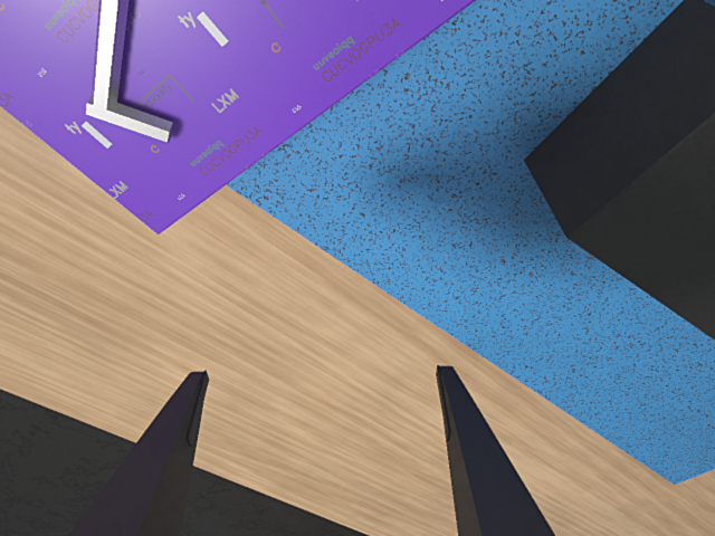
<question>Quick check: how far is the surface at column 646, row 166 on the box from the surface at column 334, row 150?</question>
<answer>4.6 inches</answer>
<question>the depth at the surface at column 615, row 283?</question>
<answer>10.4 inches</answer>
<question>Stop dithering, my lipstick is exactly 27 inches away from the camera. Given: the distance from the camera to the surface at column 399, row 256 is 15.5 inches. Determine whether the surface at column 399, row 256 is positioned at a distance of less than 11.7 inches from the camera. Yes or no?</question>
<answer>no</answer>
